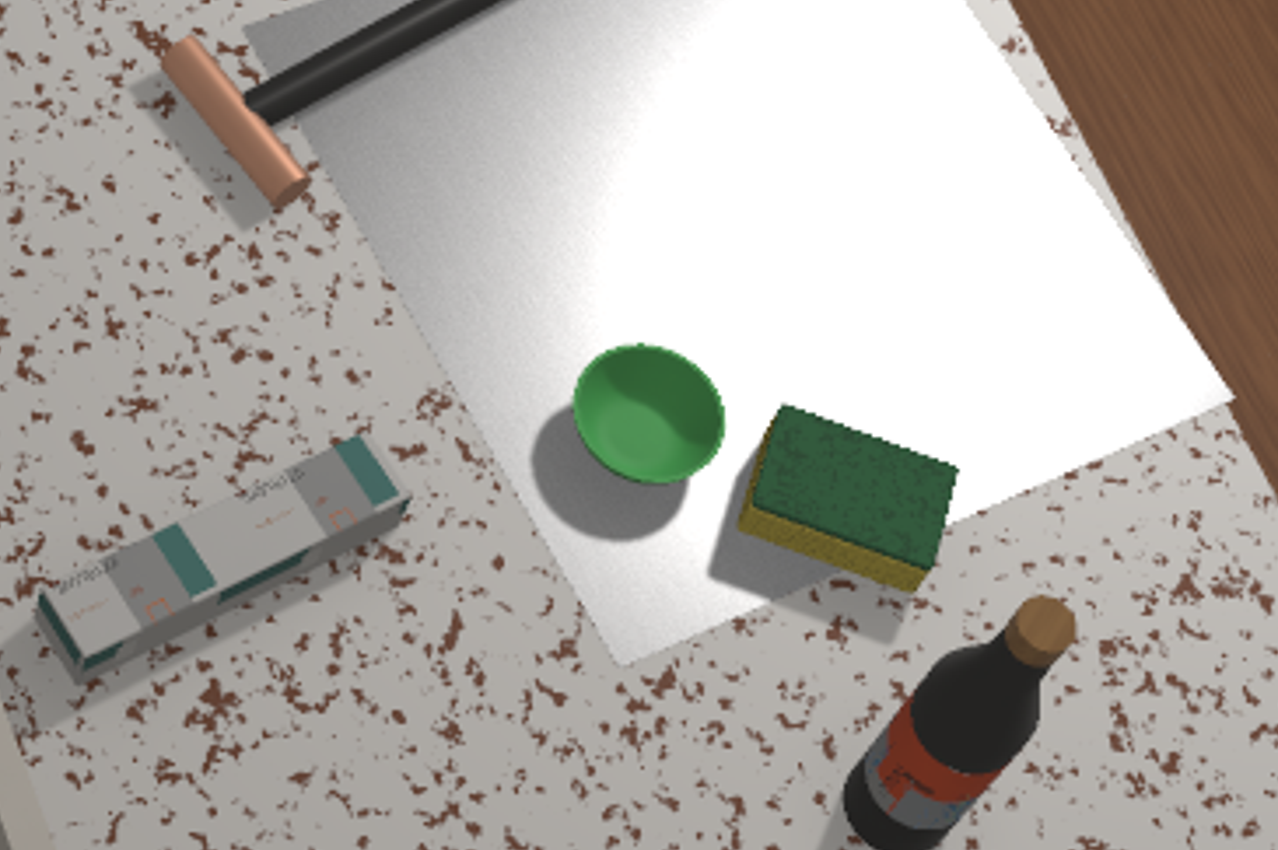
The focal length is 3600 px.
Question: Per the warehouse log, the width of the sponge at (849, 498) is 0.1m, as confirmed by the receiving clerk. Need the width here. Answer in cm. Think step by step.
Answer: Real size ≈ 10.0 cm, as given
No estimate is needed, so the answer is 10.0 cm.
